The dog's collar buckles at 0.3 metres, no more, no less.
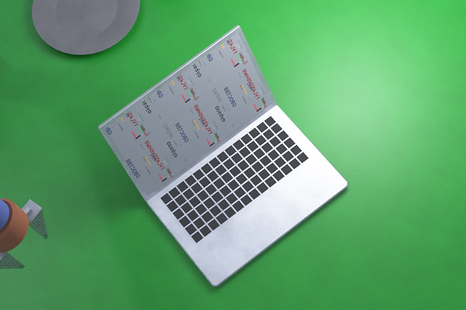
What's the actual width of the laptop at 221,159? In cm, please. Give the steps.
Depth ≈ 172.9 cm
Edges: (152, 210), (285, 113)
Apparent span = sqrt((285 - 152)^2 + (210 - 113)^2) = 165 px
Focal length ≈ 920 px
Physical span = depth * apparent span / focal length = 172.9 * 165 / 920 = 31.0 cm
